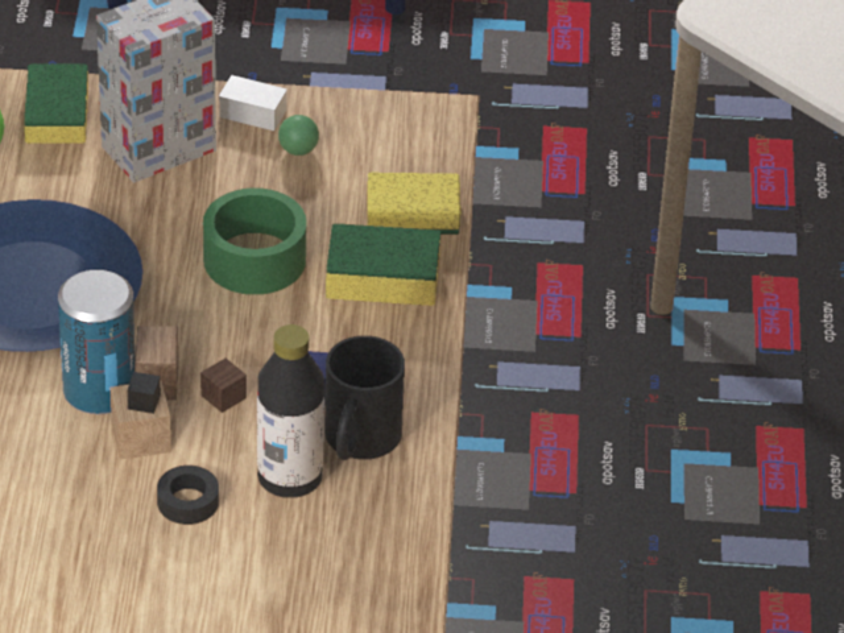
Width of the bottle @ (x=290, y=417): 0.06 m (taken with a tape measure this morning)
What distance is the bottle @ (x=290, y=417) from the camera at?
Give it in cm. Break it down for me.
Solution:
True size ≈ 6.0 cm (given)
Edges: (257, 411), (323, 411)
Size in pixels = 323 - 257 = 66 px
Focal length ≈ 3520 px
Depth = focal length × true size / size in pixels = 3520 × 6.0 / 66 = 320.0 cm
